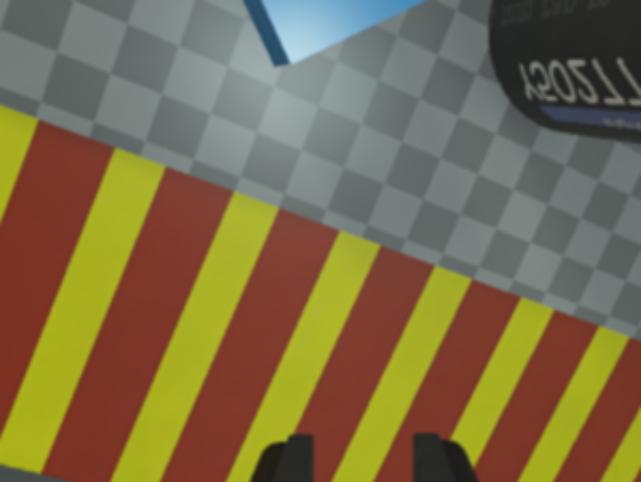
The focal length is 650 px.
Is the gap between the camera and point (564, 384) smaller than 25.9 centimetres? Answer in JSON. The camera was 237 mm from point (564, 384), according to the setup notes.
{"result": true}
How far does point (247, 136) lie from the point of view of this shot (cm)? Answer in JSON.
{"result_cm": 19.5}
